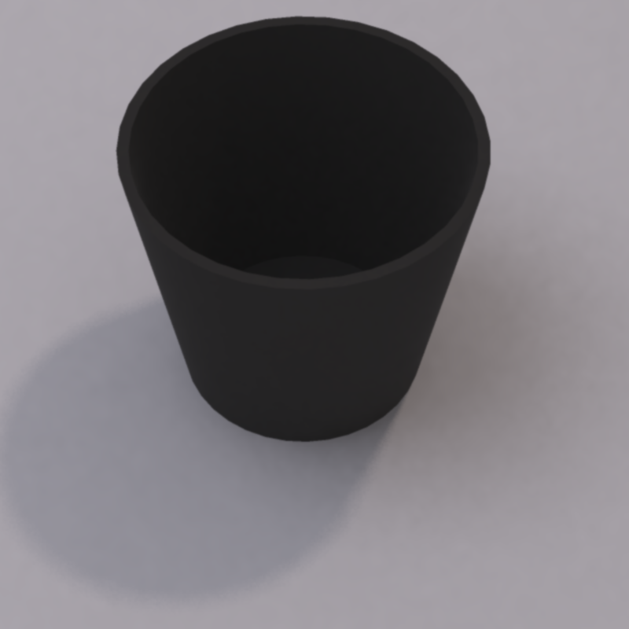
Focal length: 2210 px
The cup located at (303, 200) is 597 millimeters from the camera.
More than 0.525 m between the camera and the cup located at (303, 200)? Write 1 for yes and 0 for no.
1
